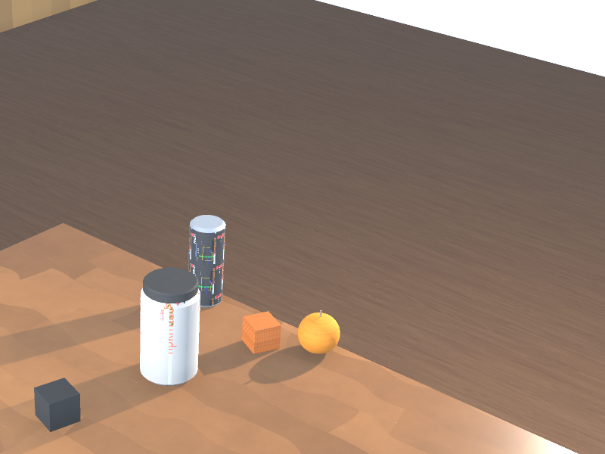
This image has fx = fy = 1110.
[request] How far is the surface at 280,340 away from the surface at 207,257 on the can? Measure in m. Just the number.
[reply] 0.17
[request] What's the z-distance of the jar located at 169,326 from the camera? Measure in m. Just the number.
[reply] 1.44
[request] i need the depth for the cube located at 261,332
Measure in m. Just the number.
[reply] 1.56
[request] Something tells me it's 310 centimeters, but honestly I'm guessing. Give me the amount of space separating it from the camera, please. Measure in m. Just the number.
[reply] 1.56
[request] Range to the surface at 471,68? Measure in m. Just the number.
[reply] 5.72
